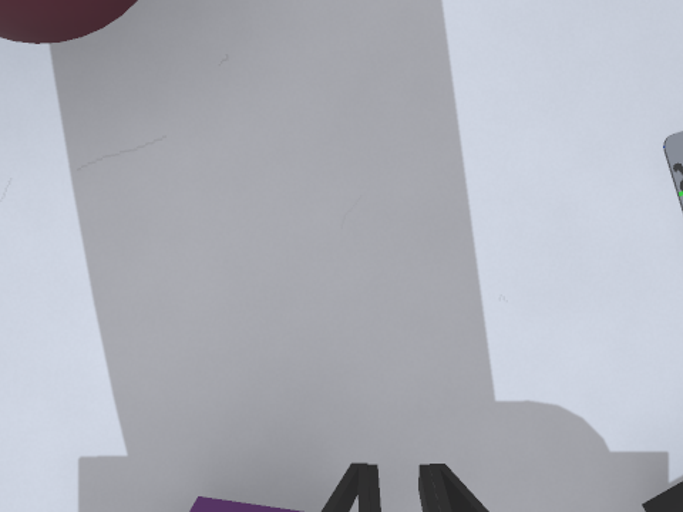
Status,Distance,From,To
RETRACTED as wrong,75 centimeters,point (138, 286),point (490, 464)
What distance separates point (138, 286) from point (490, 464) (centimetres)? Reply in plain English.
It's about 9.4 centimeters.
